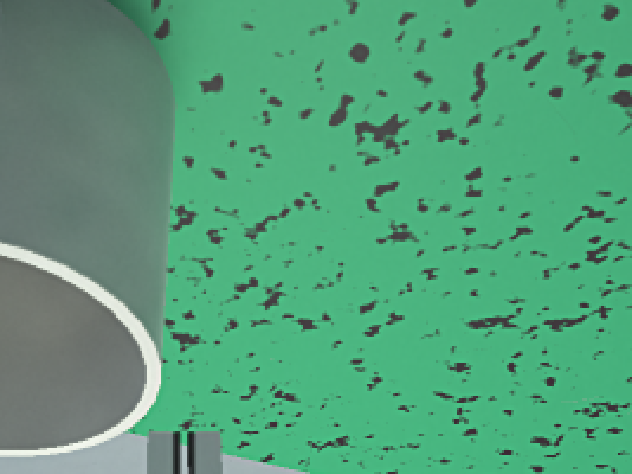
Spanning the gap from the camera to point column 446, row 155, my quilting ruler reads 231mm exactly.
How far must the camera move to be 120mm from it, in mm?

111mm

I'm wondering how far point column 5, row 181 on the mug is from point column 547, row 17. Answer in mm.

143mm

